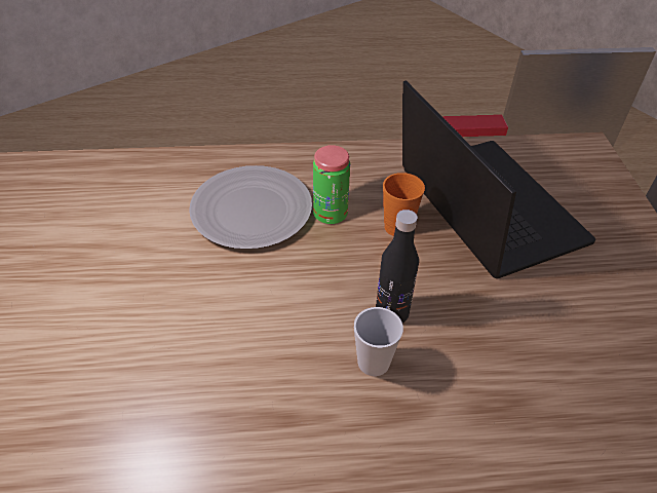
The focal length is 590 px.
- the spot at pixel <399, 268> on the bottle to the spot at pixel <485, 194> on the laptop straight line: 218 mm
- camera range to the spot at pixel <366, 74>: 3358 mm
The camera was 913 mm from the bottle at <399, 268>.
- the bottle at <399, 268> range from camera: 913 mm
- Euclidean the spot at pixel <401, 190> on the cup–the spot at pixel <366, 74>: 2371 mm
